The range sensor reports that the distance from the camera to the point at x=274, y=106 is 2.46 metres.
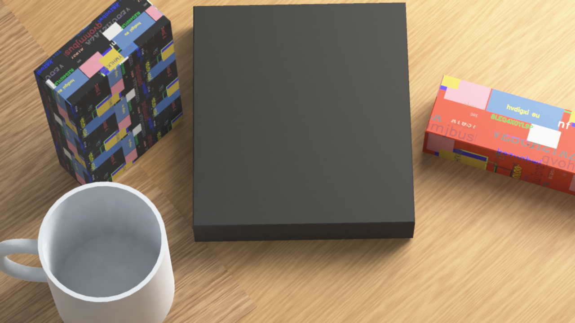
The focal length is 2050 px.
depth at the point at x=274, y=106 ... 2.46 metres
